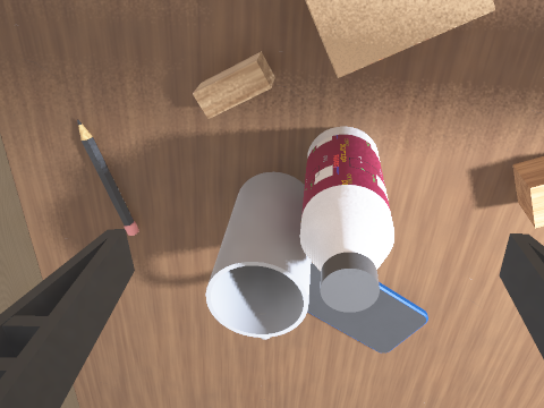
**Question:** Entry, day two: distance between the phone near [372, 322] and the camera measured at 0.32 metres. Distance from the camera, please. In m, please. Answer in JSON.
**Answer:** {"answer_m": 0.32}

